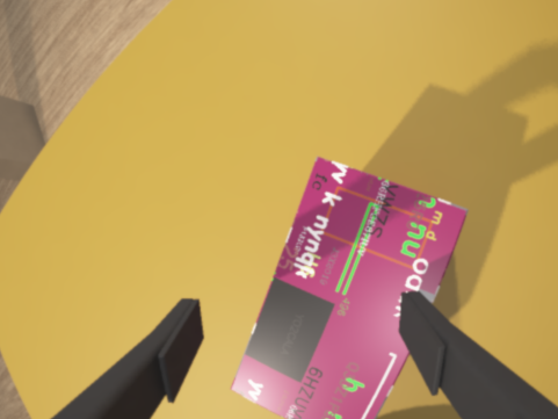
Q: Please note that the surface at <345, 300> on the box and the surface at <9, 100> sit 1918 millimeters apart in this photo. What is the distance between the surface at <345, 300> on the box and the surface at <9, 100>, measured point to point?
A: I get 1918 millimeters.
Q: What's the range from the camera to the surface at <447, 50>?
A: 222 millimeters from the camera.
